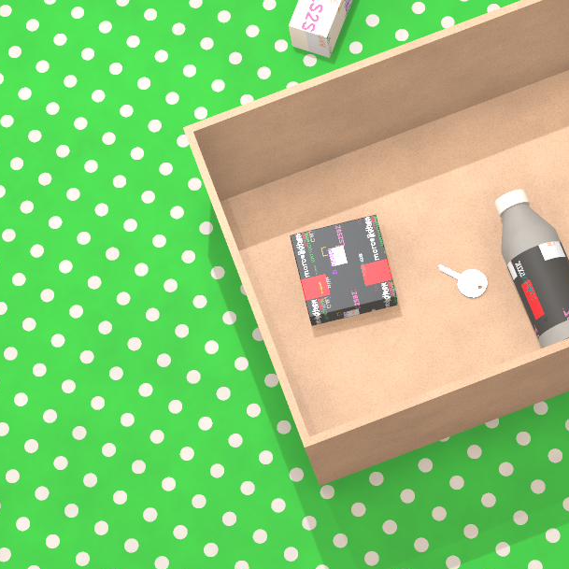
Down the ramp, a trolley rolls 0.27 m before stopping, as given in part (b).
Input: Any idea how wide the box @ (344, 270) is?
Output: around 0.08 m
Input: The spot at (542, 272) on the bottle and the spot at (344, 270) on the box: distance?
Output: around 0.18 m
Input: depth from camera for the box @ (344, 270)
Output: around 1.45 m
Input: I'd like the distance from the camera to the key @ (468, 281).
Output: around 1.47 m
